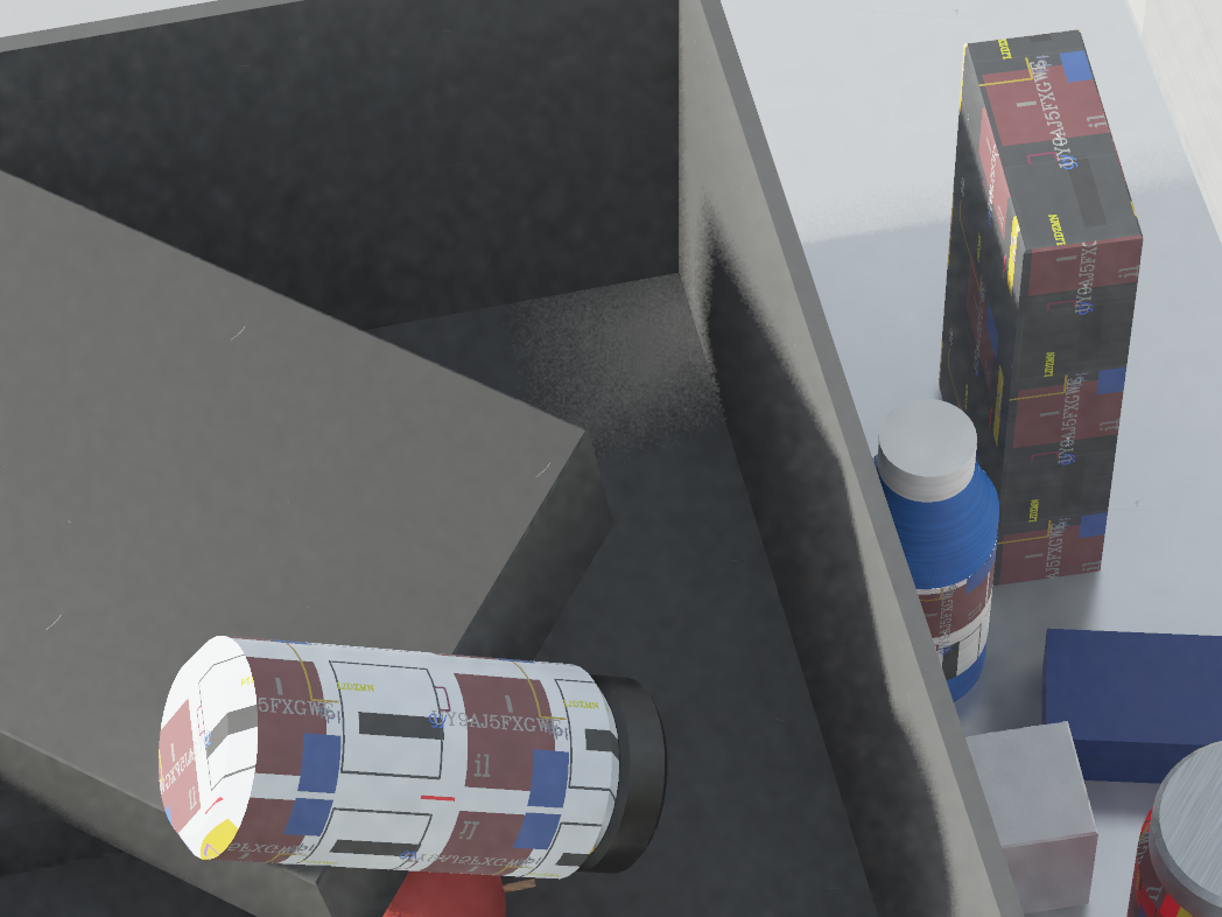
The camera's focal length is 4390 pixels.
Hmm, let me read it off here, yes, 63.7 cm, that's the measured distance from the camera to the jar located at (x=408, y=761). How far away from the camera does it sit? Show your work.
Depth = 63.7 cm (given)
There's nothing to calculate: the depth is 63.7 cm.
